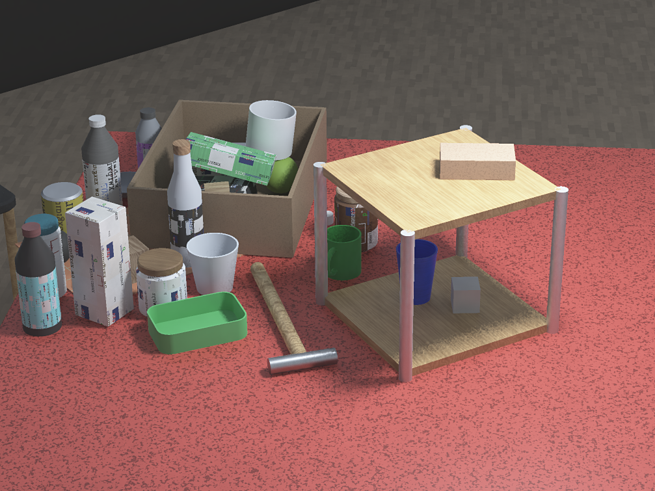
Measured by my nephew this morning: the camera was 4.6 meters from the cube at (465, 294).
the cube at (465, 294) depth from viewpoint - 4.6 meters.
